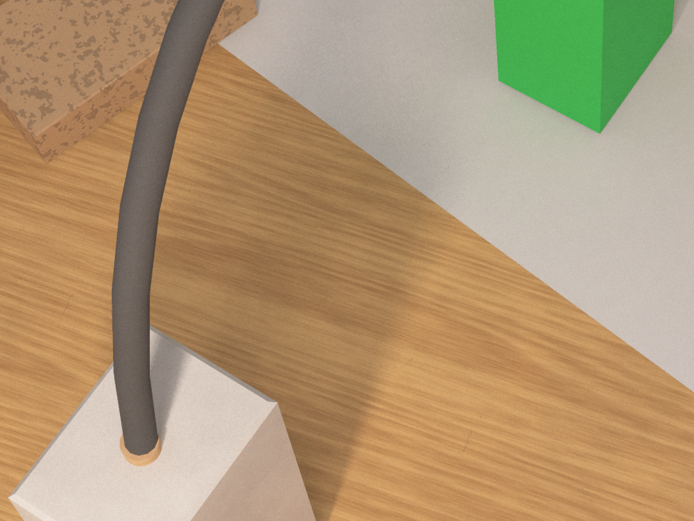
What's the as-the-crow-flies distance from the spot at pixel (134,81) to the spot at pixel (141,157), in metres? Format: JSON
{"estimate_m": 0.32}
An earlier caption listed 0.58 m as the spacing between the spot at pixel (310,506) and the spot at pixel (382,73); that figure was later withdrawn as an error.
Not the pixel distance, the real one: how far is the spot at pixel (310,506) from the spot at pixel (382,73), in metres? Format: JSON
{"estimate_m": 0.22}
